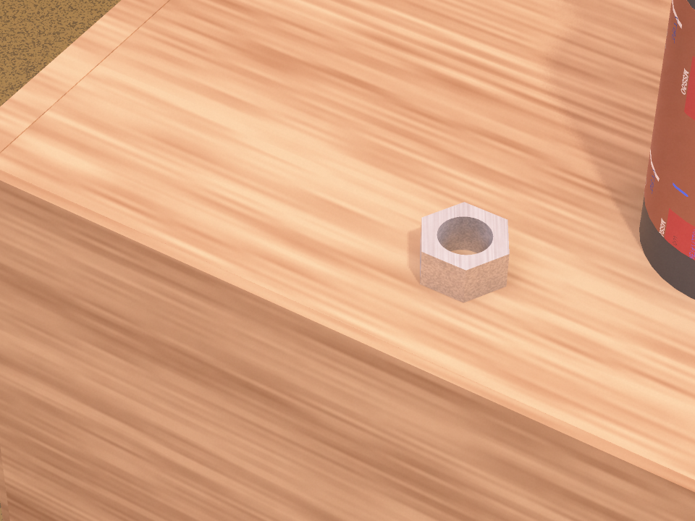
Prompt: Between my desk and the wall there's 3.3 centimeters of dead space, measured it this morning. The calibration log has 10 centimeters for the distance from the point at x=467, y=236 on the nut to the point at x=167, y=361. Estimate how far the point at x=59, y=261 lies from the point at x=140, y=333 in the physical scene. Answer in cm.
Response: About 3.2 centimeters

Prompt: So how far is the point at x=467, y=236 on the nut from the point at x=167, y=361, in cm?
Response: 10 centimeters

